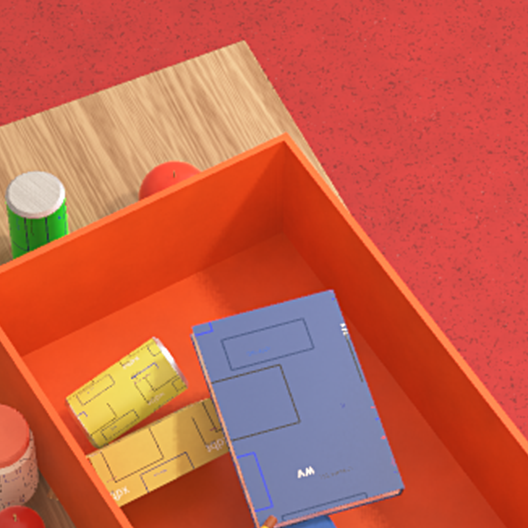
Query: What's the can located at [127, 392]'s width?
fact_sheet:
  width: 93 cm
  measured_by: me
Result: It looks closer to 7 cm, so I'd double-check that 93 cm.
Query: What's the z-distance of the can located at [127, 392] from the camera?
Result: 279 cm
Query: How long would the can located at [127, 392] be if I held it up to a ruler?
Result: 12 cm
